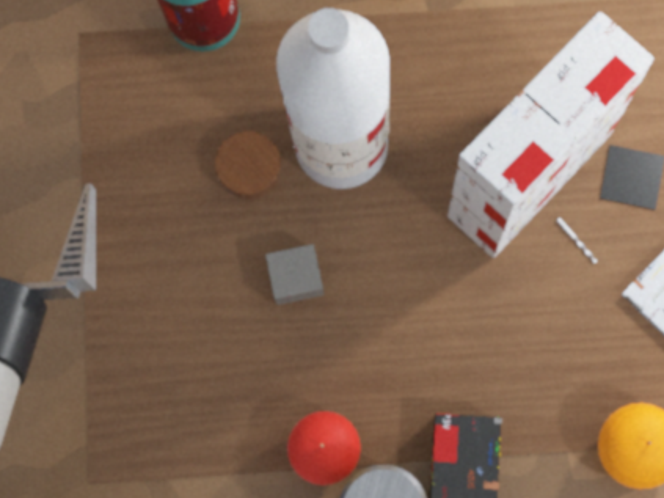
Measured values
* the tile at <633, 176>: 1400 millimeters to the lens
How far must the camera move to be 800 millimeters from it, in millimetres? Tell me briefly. That would be 600 millimeters.
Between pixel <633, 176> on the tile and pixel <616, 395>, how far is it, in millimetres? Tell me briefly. 218 millimeters
